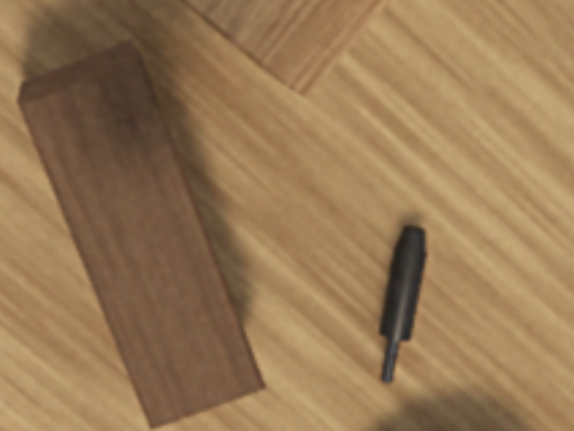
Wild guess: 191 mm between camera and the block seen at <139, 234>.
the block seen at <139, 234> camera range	252 mm
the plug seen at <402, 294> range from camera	299 mm
